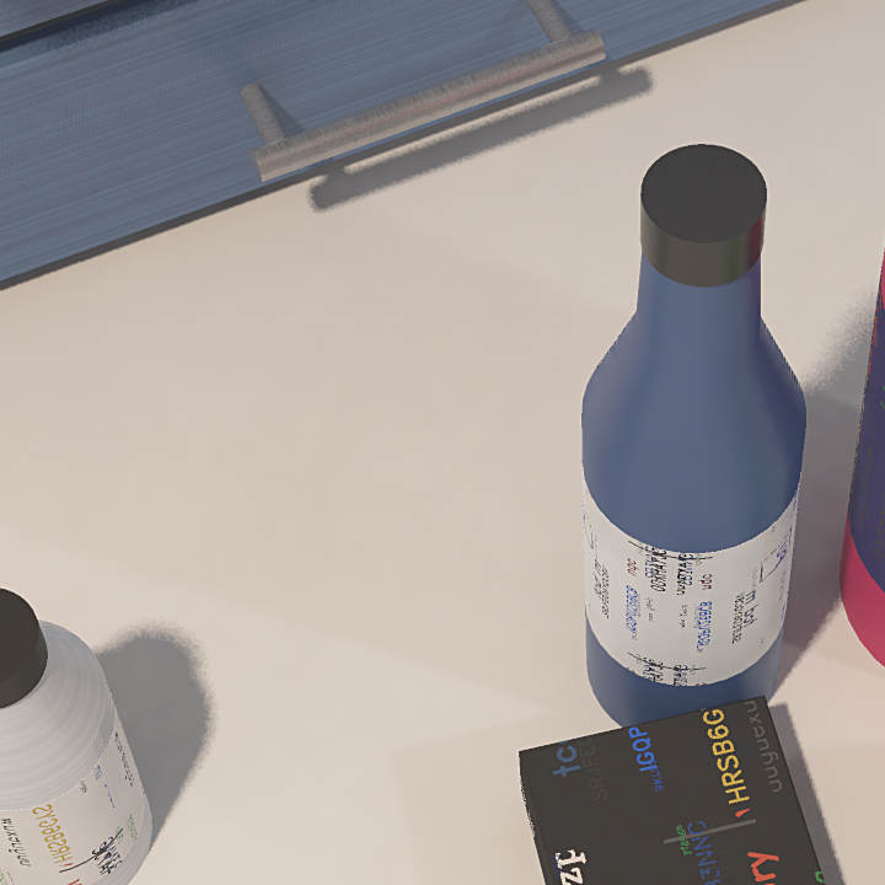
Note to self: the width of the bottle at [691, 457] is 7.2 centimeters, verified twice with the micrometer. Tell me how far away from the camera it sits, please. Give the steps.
True size = 7.2 cm (as stated)
Opposite edges: (582, 435), (804, 435)
Size in pixels = 804 - 582 = 222 px
Focal length ≈ 2600 px
Distance = focal length × true size / size in pixels = 2600 × 7.2 / 222 = 84.3 cm
